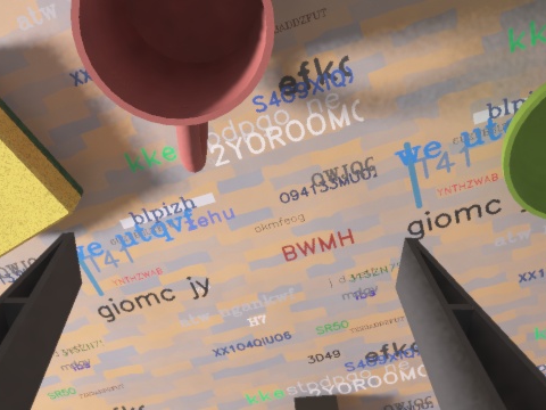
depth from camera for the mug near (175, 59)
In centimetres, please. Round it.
~28 cm.
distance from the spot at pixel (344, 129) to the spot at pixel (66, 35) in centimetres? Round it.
~16 cm.
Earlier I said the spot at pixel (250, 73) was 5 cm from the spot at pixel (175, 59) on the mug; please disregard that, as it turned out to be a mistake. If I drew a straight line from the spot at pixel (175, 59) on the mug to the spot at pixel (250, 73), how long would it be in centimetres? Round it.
~8 cm.
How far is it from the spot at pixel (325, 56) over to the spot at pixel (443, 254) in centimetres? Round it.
~16 cm.
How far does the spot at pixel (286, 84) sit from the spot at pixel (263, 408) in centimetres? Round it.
~27 cm.
